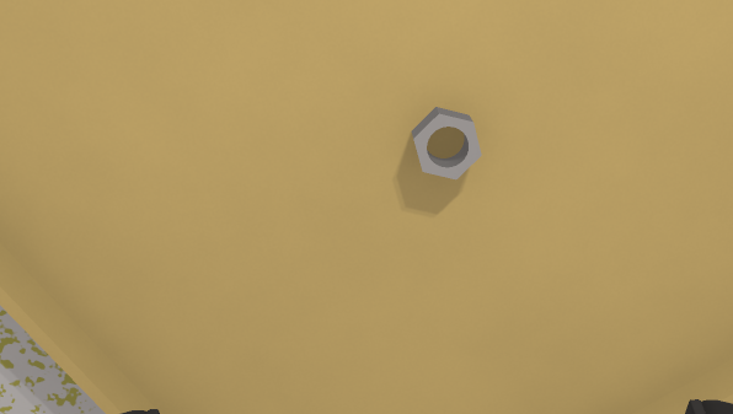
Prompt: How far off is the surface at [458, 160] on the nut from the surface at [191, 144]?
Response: 71 millimeters

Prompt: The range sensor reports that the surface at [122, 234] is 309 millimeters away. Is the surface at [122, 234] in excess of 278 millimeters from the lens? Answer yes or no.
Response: yes

